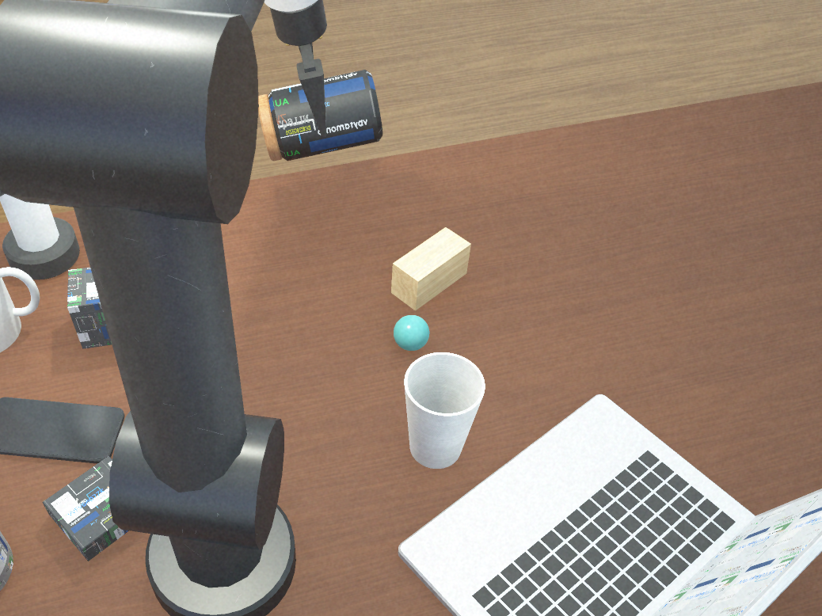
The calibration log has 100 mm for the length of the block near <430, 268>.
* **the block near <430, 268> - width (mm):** 56
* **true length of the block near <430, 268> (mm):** 100
